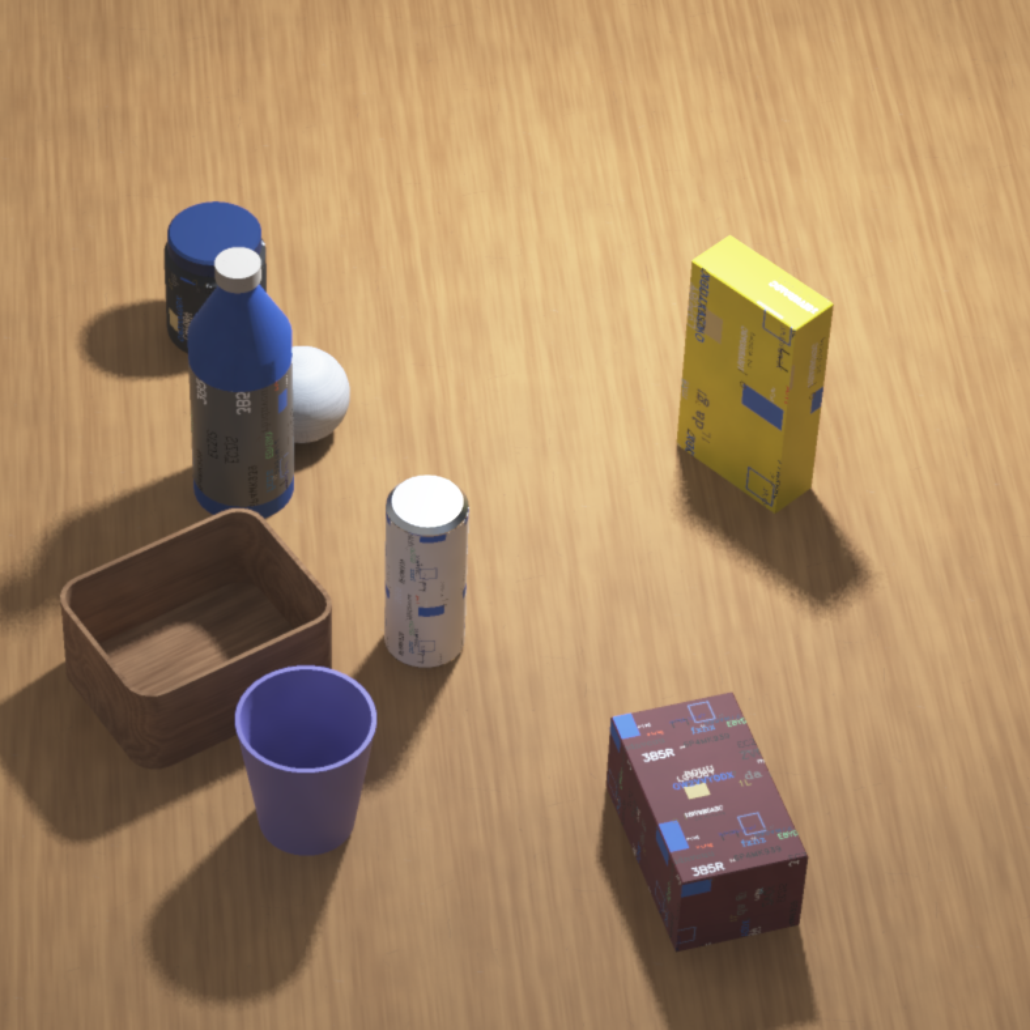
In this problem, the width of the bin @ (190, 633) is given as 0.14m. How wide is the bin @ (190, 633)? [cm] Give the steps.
True span = 14.0 cm (from the question)
No estimate is needed, so the answer is 14.0 cm.
